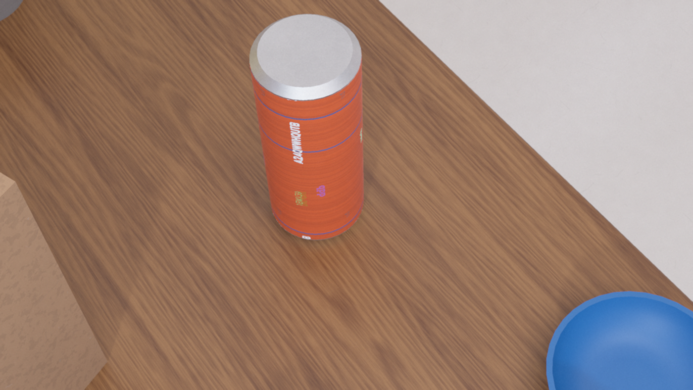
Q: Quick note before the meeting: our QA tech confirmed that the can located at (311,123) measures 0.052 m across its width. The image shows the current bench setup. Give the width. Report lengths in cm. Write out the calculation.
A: True size: about 5.2 cm, as given
There's nothing to calculate: the width is 5.2 cm.
